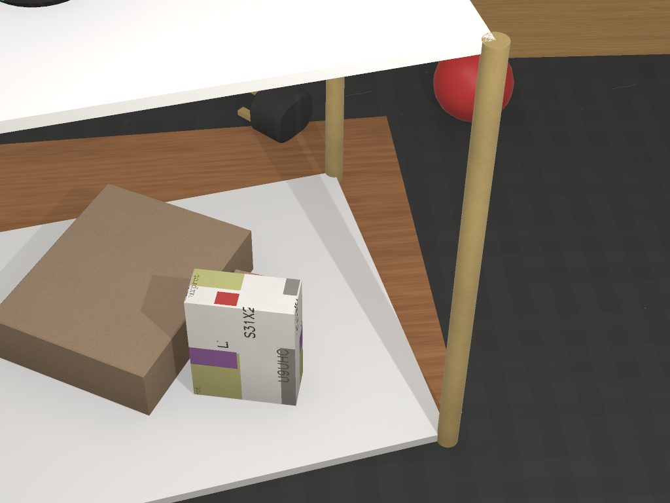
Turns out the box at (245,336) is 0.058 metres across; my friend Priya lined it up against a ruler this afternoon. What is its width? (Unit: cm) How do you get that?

Real size ≈ 5.8 cm (as stated)
Answer: 5.8 cm
